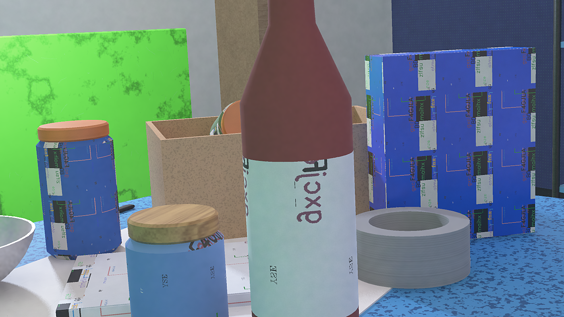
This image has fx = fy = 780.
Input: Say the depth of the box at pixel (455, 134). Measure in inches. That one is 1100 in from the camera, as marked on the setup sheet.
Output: 1100 in can't be right. It looks like about 32.4 in.
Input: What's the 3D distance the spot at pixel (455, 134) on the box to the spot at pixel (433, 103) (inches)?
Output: 1.7 in
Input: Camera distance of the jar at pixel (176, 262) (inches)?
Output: 21.8 in
